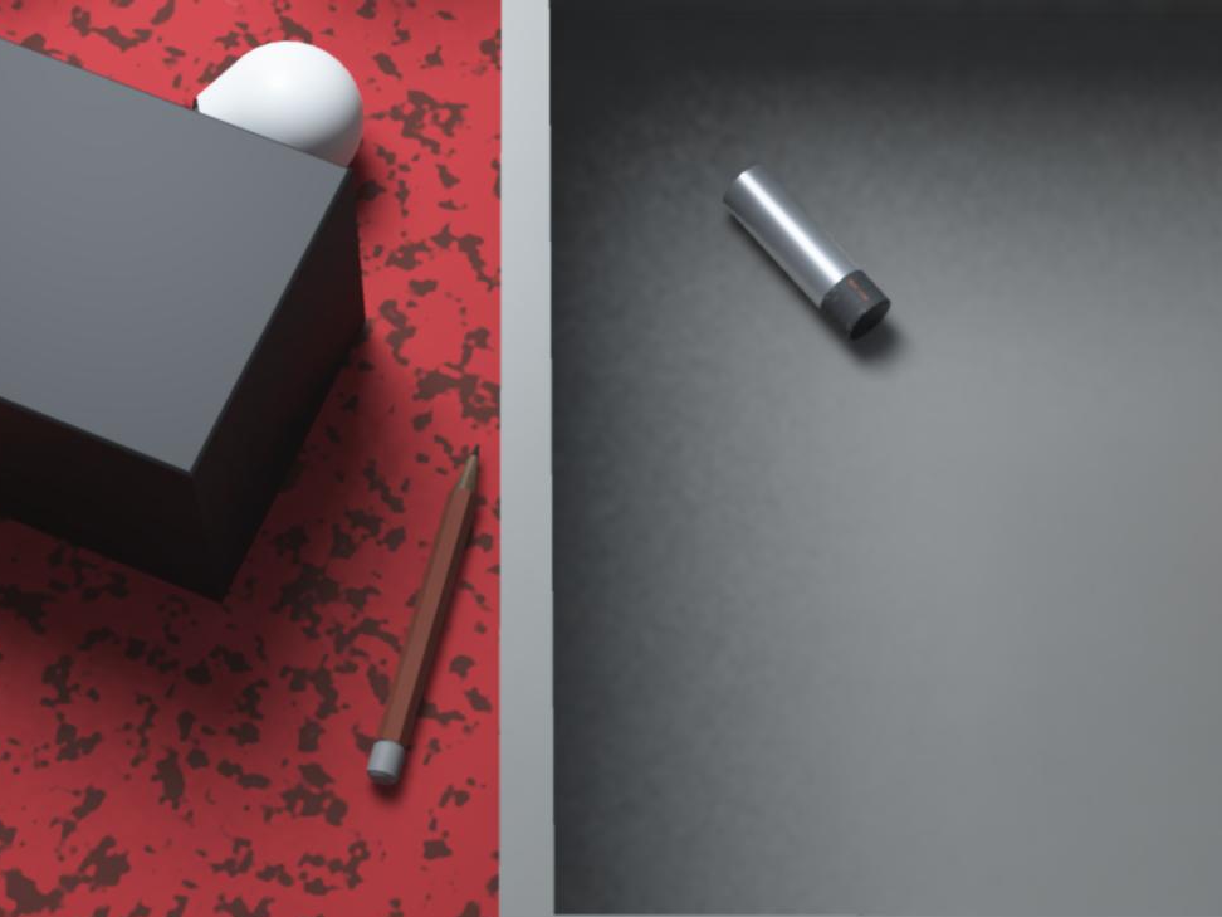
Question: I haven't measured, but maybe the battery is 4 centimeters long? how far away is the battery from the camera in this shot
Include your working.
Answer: Actual span ≈ 5.2 cm
Edges: (737, 177), (874, 326)
Apparent span = √((874 - 737)² + (326 - 177)²) = 202 px
Focal length ≈ 2760 px
Depth = focal length × actual span / apparent span = 2760 × 5.2 / 202 = 71.0 cm
